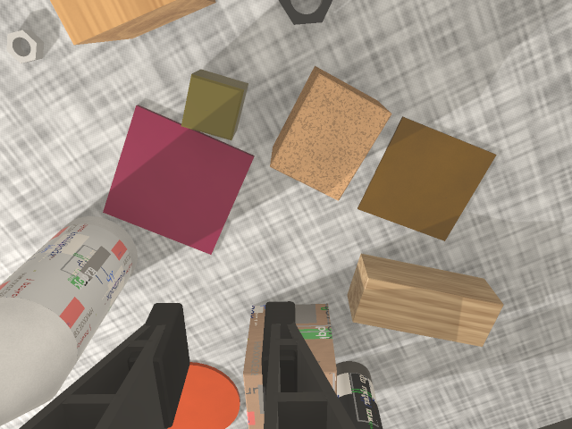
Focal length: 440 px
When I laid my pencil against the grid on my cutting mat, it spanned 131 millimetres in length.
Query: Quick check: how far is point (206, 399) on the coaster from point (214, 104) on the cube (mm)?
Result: 295 millimetres
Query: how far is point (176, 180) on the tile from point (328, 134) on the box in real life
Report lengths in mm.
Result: 131 millimetres
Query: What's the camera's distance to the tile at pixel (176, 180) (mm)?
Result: 343 millimetres
